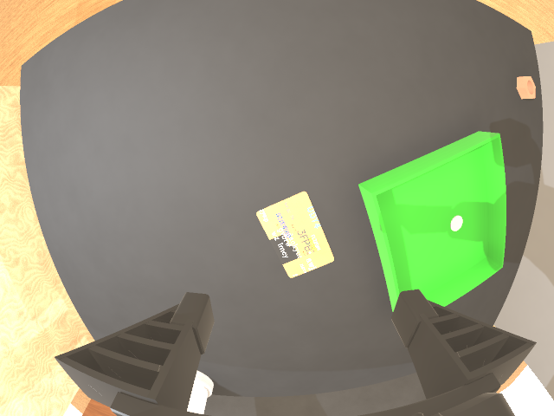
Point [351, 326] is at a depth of 28.6 cm.
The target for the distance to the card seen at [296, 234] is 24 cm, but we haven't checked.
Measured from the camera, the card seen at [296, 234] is 24.2 cm away.
